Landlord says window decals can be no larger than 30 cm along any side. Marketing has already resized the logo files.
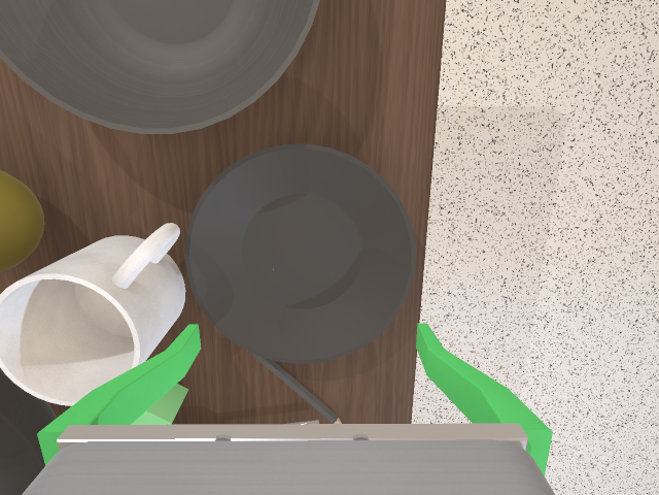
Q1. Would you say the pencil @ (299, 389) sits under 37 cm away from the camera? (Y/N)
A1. Y

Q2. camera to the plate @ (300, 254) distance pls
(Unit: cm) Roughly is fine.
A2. 28 cm

